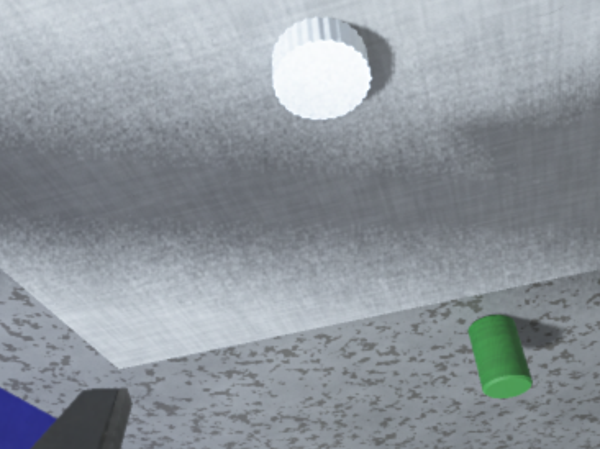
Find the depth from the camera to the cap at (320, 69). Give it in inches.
Around 7.9 inches
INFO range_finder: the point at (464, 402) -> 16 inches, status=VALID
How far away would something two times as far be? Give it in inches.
32 inches
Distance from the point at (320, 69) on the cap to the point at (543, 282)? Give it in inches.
Around 7 inches
